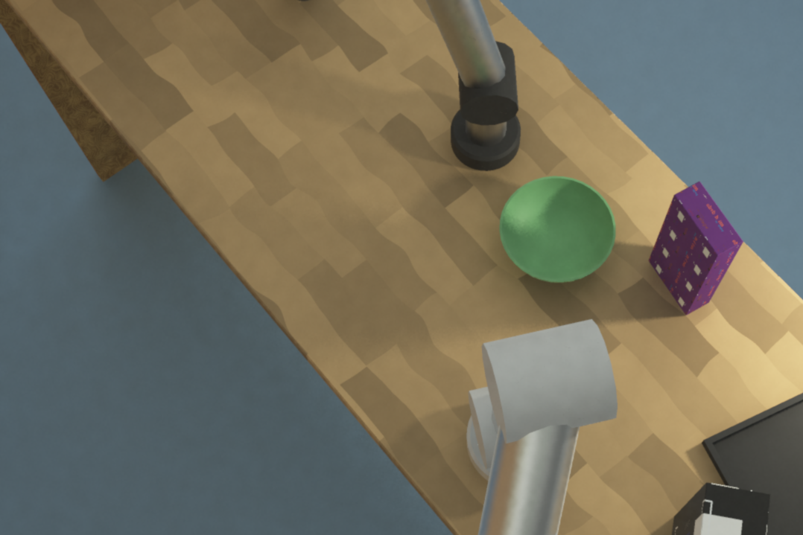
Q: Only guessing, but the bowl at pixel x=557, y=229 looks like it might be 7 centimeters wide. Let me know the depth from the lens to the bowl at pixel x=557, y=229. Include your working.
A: Real span ≈ 14.8 cm
Edge pixels: (500, 229), (615, 229)
Apparent span = 615 - 500 = 115 px
Focal length ≈ 1140 px
Distance from the camera = focal length · real span / apparent span = 1140 · 14.8 / 115 = 146.7 cm
